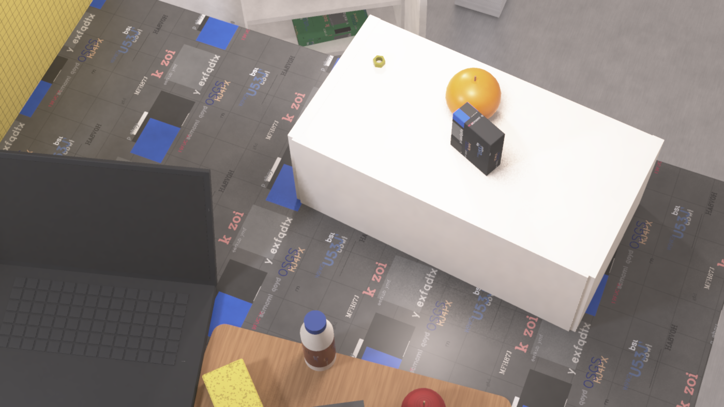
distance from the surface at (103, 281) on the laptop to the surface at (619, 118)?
Straight line: 5.2 feet.
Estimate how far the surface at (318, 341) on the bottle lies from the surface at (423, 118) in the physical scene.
About 1.1 feet, straight-line.
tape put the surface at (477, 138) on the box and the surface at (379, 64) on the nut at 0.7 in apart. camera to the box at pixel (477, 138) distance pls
Maybe 5 feet.
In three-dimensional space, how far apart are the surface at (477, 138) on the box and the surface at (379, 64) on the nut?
0.7 in can't be right. It looks like about 0.7 feet.
